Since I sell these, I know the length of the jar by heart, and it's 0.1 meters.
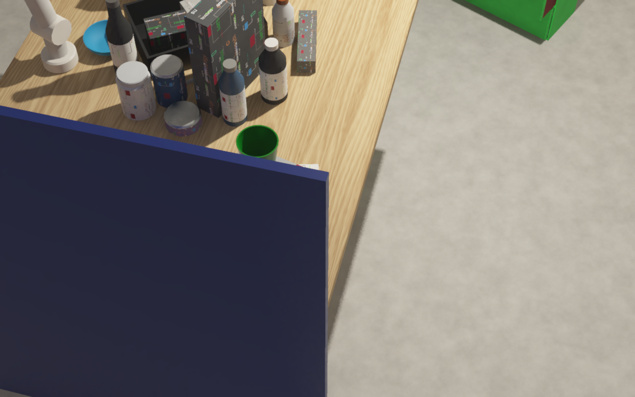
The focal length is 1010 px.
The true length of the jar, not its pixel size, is 0.1 meters.
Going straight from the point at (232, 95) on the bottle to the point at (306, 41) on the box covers 0.21 meters.
